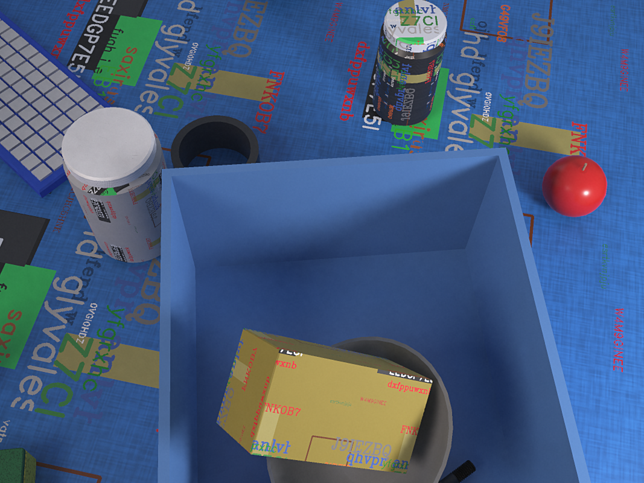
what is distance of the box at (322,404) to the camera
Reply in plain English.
Looks like 54.2cm.
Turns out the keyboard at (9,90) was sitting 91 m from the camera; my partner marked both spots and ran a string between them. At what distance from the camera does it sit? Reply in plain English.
About 91.1cm, going by the photo. Is 91 m a typo?
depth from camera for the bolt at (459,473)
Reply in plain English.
The bolt at (459,473) sits about 70.2cm away.
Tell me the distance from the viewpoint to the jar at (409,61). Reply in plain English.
81.8cm or so.
